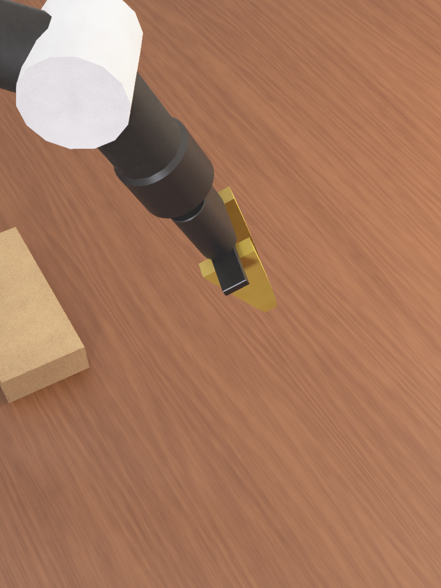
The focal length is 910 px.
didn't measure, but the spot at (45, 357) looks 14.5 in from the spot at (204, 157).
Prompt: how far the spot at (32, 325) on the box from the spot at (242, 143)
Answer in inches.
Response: ~15.4 in

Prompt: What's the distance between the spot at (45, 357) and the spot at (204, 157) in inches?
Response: ~17.2 in

